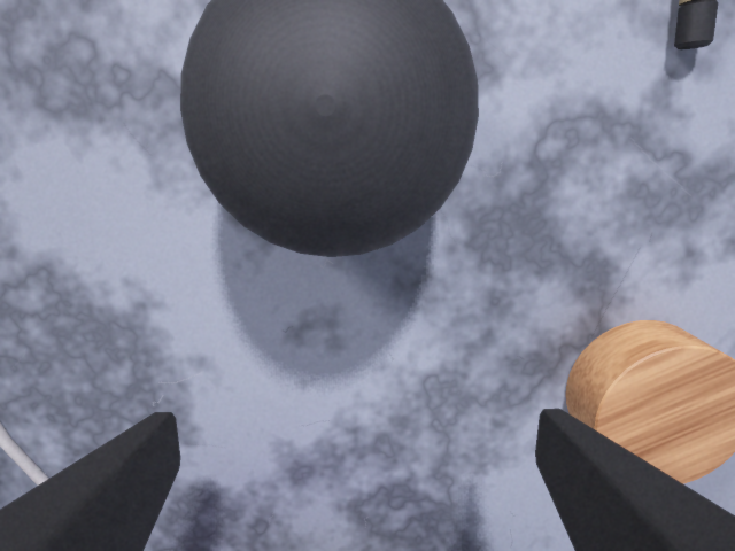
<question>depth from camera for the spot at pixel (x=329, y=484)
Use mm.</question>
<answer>Roughly 180 mm.</answer>
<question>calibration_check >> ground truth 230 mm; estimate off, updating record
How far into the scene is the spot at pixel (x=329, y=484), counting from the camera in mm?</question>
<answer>No need to estimate: it's 230 mm.</answer>
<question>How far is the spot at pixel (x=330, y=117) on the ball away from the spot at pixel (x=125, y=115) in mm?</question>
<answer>Straight line: 118 mm.</answer>
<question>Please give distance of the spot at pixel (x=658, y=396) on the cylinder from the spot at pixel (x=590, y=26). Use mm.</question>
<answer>Straight line: 145 mm.</answer>
